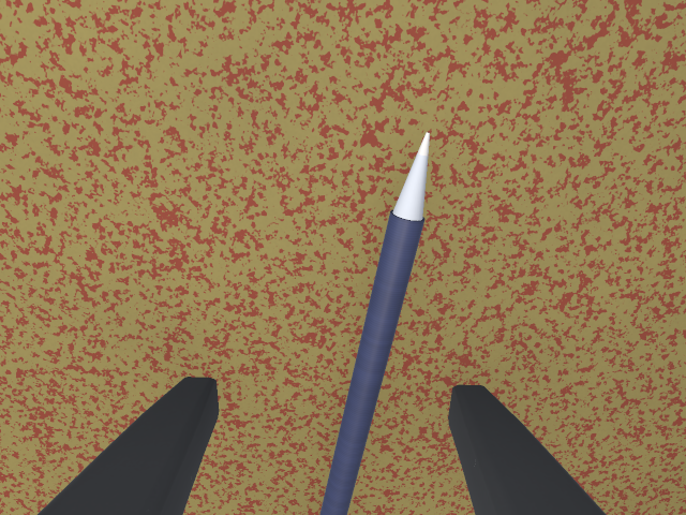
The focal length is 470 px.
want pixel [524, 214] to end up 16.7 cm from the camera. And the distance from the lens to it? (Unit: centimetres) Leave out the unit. 11.1
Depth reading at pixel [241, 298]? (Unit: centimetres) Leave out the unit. 11.8
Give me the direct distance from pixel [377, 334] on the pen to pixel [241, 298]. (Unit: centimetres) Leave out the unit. 3.5
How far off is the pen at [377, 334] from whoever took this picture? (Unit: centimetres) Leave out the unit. 11.3
